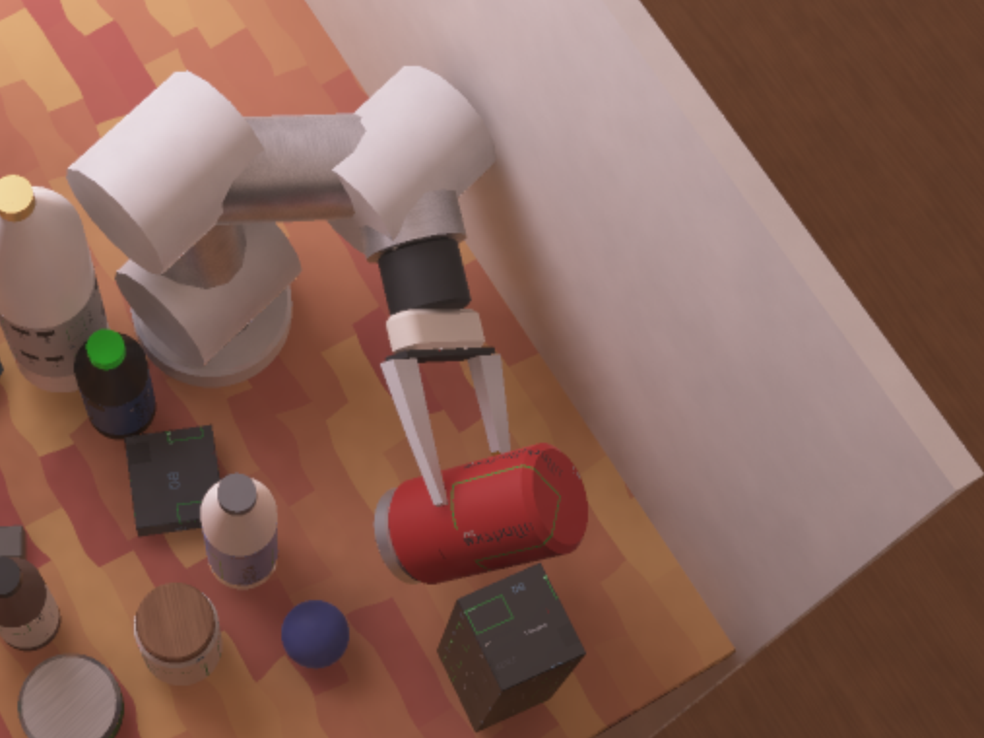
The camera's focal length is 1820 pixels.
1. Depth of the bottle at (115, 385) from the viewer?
~1.48 m.
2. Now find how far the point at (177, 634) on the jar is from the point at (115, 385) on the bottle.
~0.21 m.
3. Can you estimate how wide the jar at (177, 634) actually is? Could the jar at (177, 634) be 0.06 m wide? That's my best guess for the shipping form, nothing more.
~0.07 m.
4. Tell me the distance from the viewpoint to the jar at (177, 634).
~1.43 m.
